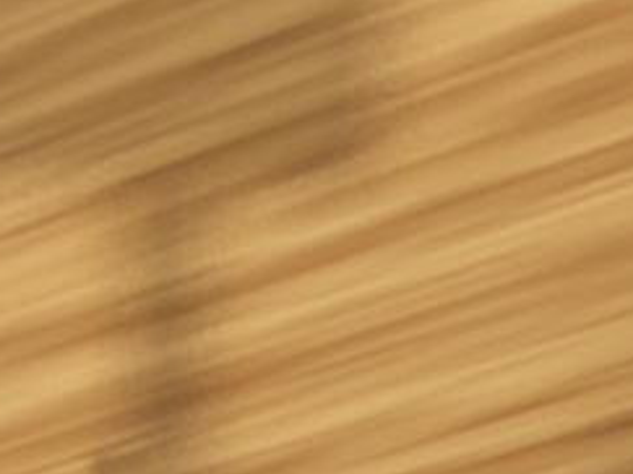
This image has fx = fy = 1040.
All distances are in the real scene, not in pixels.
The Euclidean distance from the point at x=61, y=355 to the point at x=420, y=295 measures 0.068 metres.
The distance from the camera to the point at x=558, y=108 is 0.194 metres.
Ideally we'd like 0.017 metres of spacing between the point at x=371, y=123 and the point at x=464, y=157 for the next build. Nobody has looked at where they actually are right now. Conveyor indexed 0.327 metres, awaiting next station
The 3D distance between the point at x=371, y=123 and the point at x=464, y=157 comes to 0.018 metres.
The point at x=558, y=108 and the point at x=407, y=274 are 0.038 metres apart.
